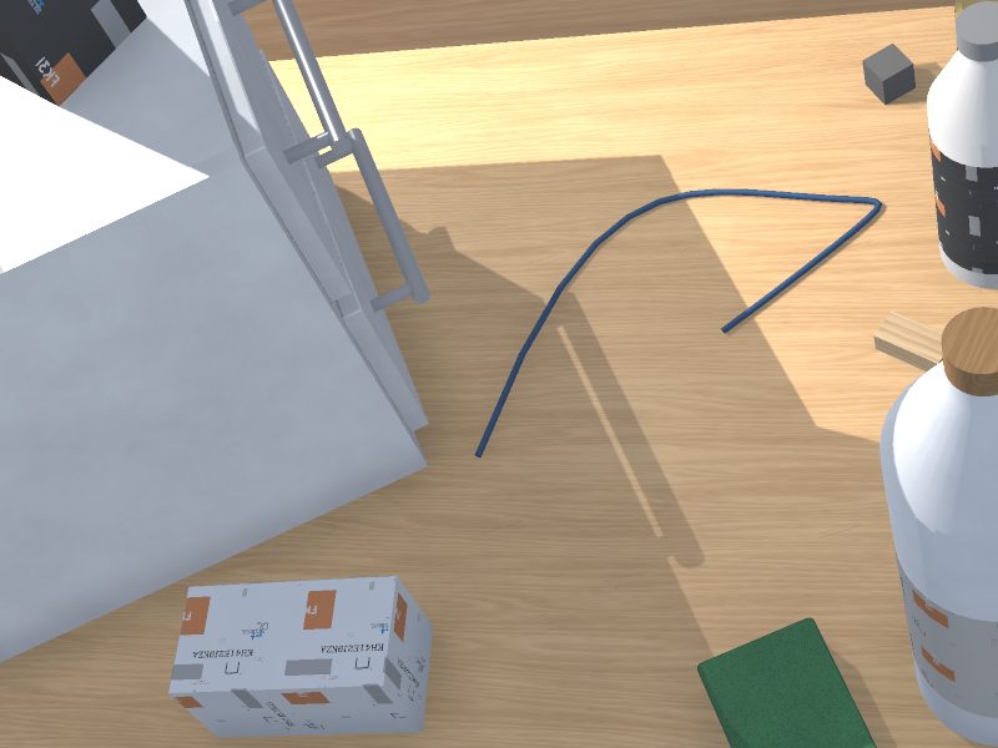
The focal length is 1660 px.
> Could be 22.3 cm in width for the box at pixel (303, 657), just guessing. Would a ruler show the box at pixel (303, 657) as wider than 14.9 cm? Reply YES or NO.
NO.
